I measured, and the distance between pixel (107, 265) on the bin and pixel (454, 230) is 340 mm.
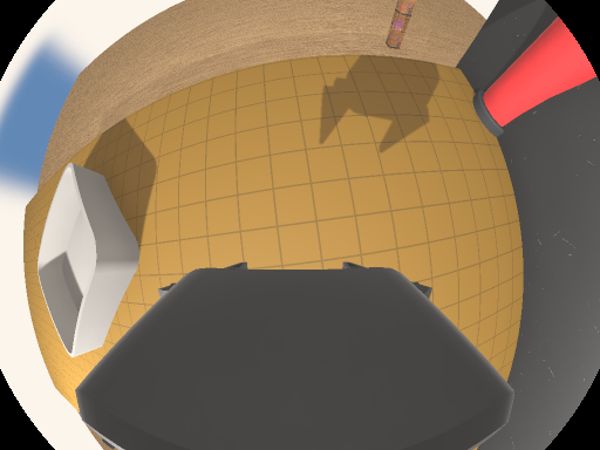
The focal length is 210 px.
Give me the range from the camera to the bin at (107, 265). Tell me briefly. That's 136 mm.
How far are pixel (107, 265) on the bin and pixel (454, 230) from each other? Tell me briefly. 340 mm
